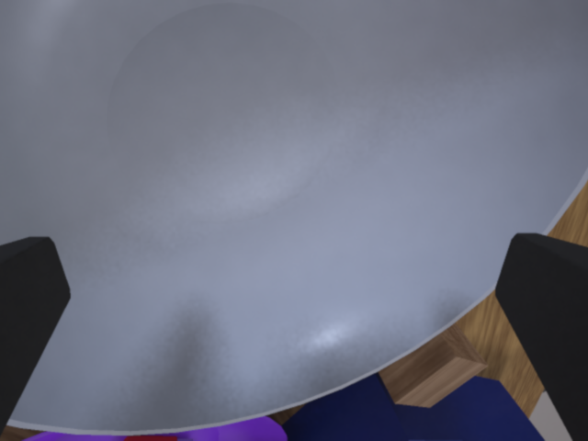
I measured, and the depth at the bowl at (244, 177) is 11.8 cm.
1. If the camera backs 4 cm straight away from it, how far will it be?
15.8 cm
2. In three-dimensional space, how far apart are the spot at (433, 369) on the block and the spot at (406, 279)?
6.3 cm
